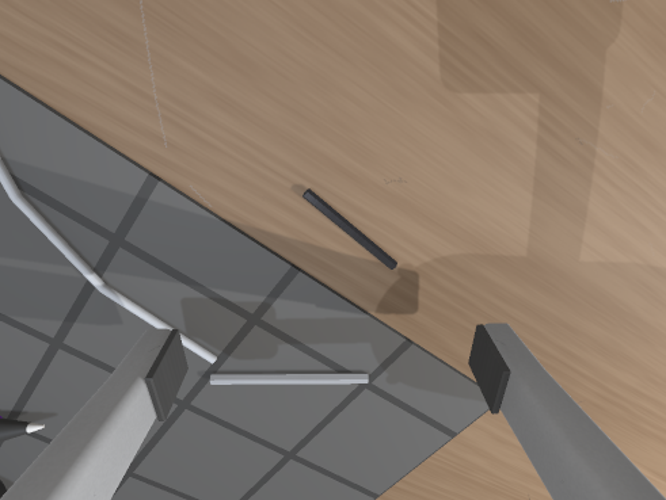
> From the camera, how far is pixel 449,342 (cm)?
~15.4 cm
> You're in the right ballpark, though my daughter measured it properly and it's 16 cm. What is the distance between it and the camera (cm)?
16 cm
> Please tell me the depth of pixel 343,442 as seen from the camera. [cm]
~18.3 cm
